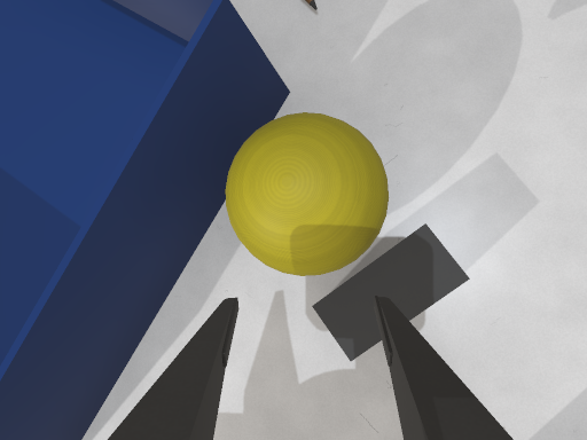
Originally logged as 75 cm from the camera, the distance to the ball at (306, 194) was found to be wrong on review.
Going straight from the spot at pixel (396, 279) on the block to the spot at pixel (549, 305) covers 7 cm.
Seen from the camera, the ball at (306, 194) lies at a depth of 15.2 cm.
